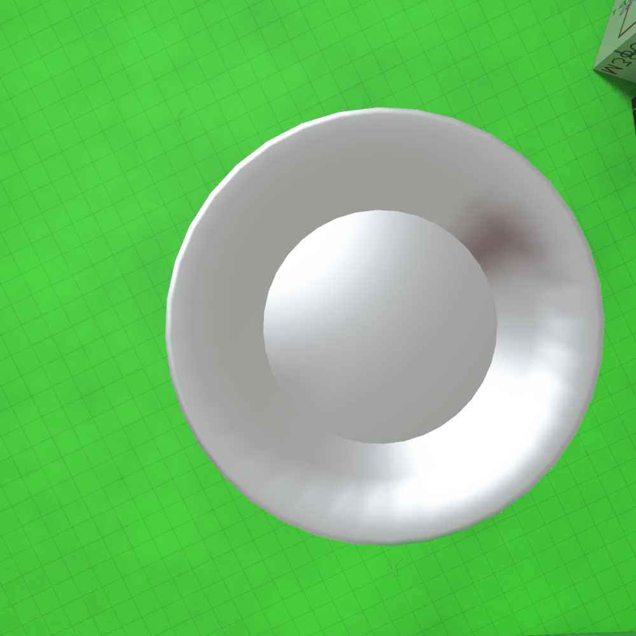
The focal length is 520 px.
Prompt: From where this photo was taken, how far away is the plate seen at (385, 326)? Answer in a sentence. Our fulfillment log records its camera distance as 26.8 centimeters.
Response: The distance from the camera to the plate seen at (385, 326) is 26.8 centimeters.

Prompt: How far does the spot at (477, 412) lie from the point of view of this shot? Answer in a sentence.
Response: Along the camera's viewing axis, the spot at (477, 412) is 26.7 centimeters out.

